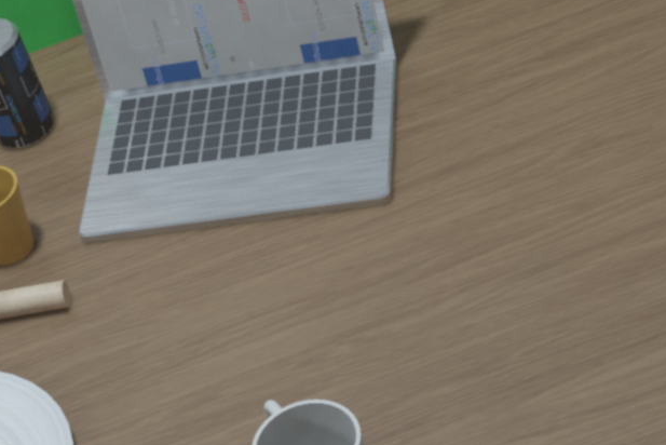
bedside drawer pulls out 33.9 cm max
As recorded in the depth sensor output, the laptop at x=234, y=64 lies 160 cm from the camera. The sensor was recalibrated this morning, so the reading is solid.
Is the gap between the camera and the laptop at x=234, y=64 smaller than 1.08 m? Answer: no
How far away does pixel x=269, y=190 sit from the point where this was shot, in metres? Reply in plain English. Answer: 1.5 m from the camera.
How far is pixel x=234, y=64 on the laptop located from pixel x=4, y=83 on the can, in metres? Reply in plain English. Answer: I get 0.18 m.
